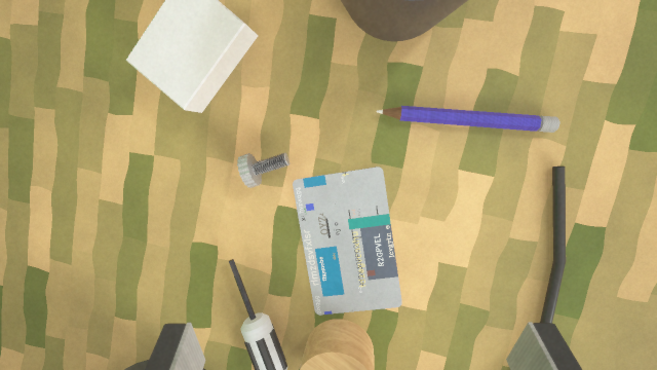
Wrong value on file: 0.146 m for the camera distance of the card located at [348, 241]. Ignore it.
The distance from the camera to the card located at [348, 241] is 0.202 m.
